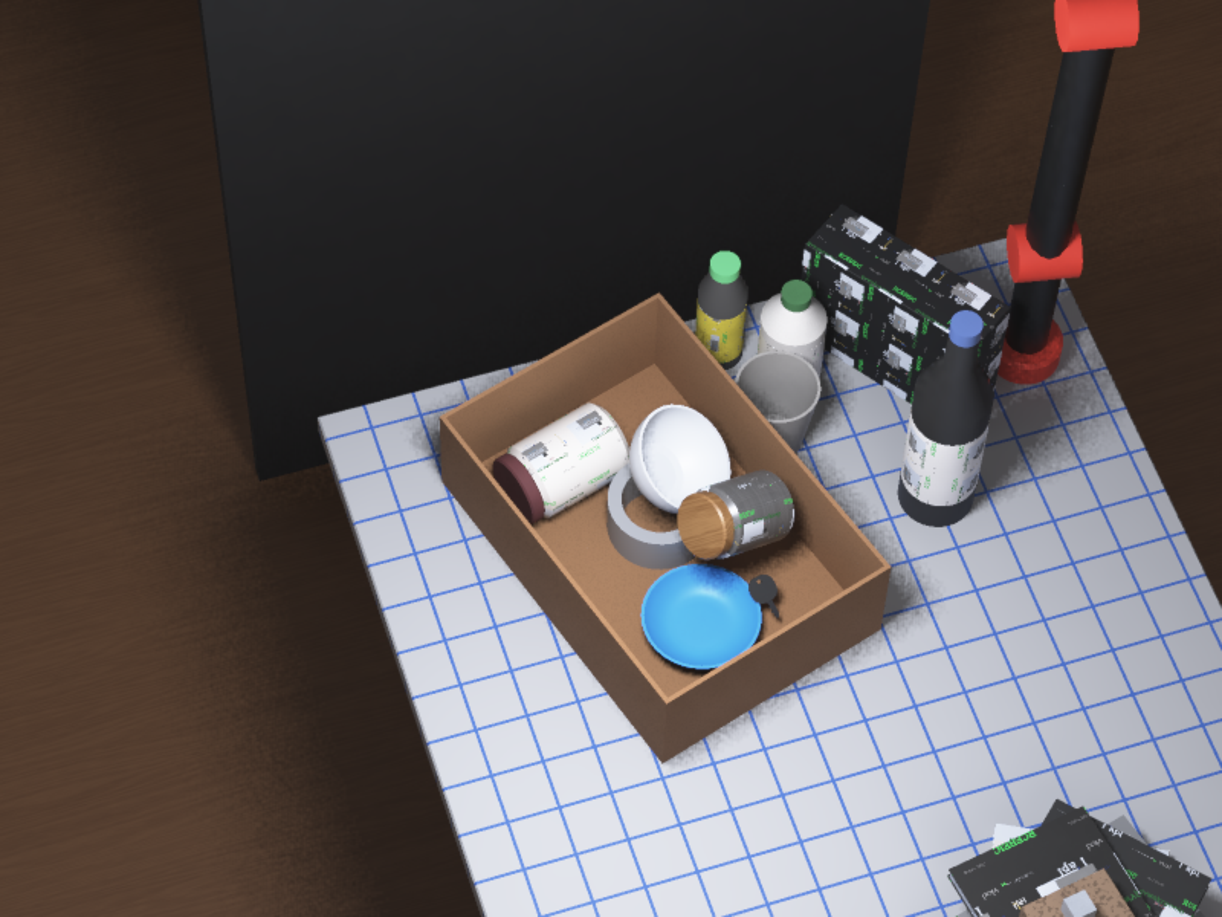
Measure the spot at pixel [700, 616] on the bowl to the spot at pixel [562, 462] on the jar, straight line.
Around 0.7 feet.
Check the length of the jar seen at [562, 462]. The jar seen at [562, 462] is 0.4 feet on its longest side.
0.4 feet.
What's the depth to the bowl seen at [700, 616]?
Around 10.9 feet.
